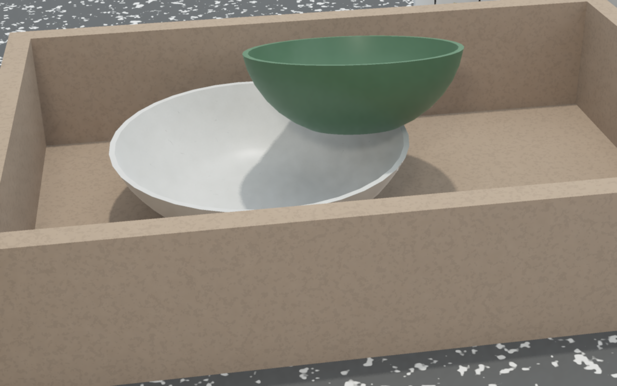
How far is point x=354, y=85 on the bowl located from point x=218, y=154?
13.9cm.
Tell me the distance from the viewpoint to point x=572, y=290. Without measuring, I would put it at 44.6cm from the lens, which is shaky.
48.4cm.
